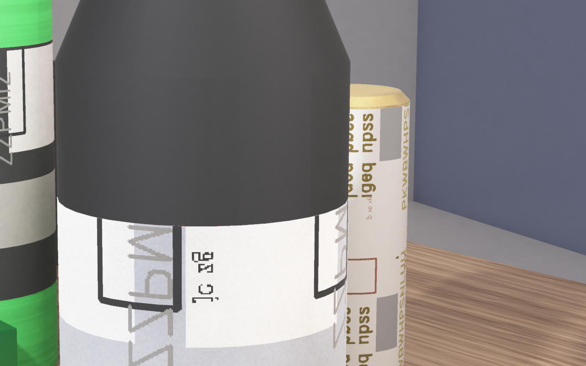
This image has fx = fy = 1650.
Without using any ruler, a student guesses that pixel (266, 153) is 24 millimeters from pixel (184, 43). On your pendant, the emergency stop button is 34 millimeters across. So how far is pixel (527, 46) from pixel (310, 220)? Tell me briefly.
The distance is about 4093 millimeters.
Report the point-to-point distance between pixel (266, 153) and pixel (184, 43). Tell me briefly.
33 millimeters or so.
